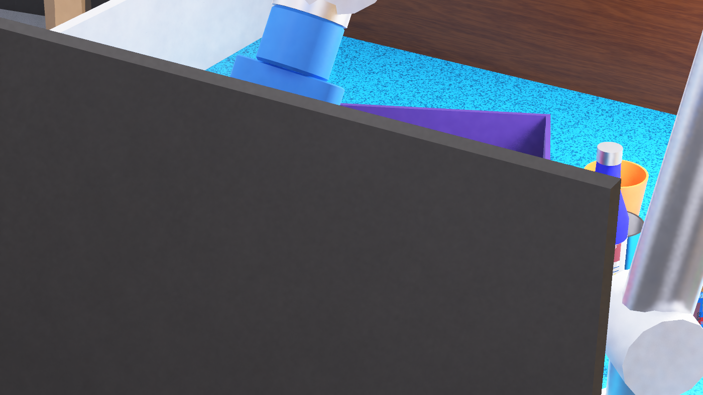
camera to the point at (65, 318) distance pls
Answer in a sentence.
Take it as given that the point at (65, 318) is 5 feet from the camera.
The camera is 5 feet from the point at (65, 318).
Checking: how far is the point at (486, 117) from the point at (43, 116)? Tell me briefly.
3.2 feet
